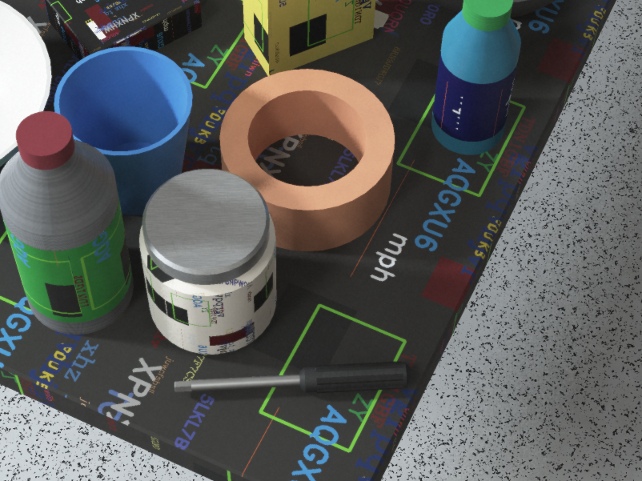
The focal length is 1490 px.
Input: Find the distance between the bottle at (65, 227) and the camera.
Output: Around 83 cm.
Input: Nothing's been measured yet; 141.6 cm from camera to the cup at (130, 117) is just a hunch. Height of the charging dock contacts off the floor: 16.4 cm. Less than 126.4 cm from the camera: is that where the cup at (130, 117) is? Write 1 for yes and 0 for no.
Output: 1
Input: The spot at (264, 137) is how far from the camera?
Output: Around 99.3 cm.
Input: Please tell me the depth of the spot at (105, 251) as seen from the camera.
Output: Around 86.7 cm.
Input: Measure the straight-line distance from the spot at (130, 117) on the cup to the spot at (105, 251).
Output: Around 14.6 cm.
